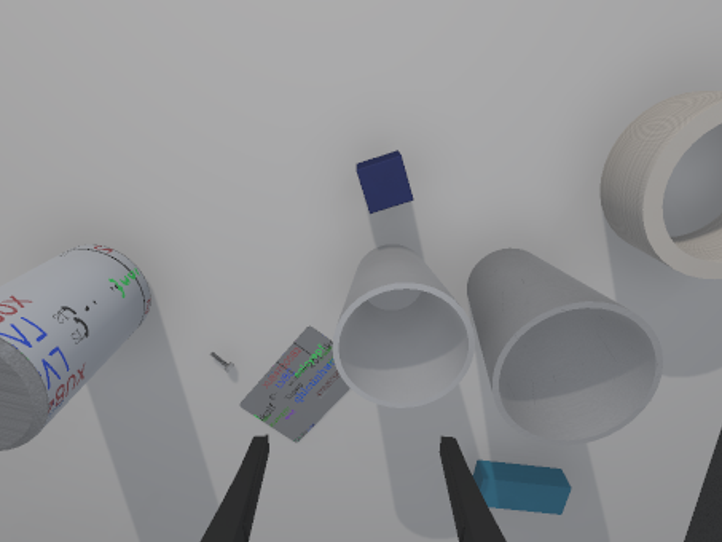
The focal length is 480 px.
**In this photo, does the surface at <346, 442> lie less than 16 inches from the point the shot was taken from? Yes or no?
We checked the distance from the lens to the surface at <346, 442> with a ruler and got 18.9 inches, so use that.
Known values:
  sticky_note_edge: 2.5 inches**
no

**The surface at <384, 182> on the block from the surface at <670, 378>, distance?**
13.2 inches

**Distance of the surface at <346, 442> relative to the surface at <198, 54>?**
14.5 inches

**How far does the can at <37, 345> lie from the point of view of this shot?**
11 inches

